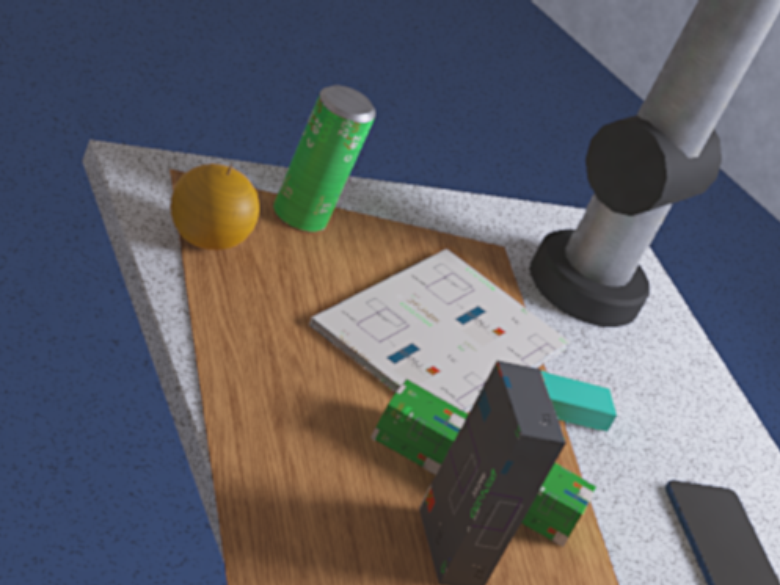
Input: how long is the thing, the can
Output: It measures roughly 0.14m.
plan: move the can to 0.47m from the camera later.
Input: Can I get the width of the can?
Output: Looks like 0.05m.
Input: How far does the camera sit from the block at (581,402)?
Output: Close to 1.81m.
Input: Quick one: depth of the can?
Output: Roughly 1.84m.
